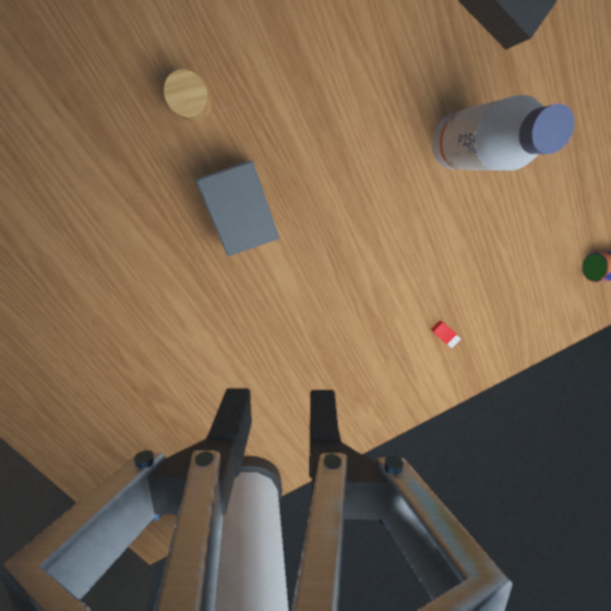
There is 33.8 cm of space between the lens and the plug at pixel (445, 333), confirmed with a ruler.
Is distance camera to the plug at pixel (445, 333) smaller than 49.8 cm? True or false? True.
